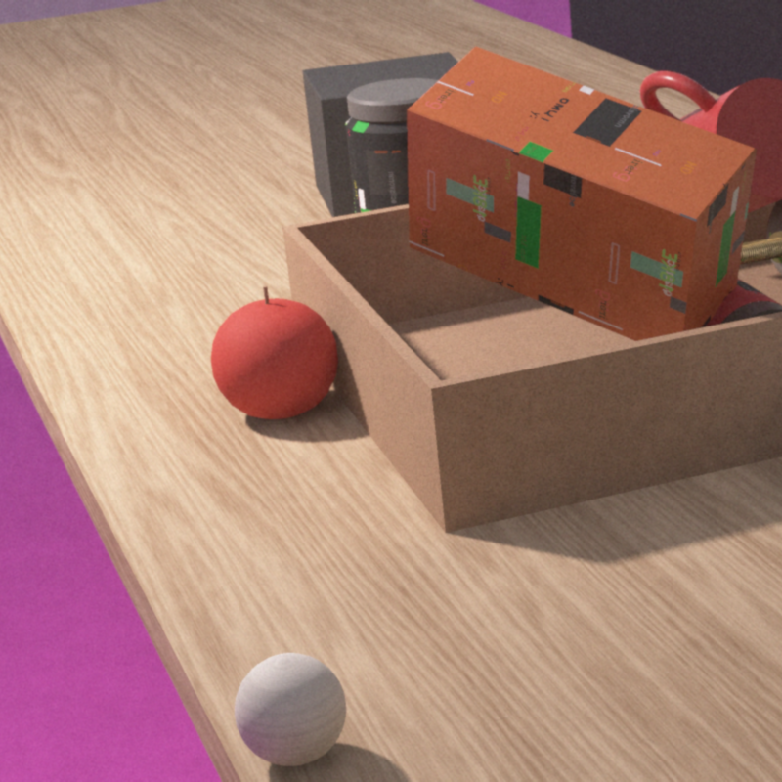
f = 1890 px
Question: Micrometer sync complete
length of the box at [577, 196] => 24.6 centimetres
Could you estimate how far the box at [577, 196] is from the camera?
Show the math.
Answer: Physical size: about 24.6 cm, as given
Endpoints: (407, 139), (739, 260)
Apparent size = sqrt((739 - 407)^2 + (260 - 139)^2) = 353 px
Distance from the camera = focal length * physical size / apparent size = 1890 * 24.6 / 353 = 131.7 cm
